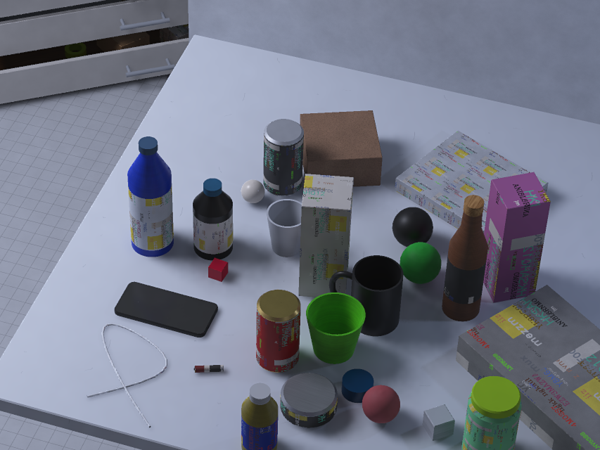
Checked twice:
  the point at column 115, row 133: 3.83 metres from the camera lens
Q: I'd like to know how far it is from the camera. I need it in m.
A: 3.83 metres
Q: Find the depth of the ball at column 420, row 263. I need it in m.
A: 2.63 metres
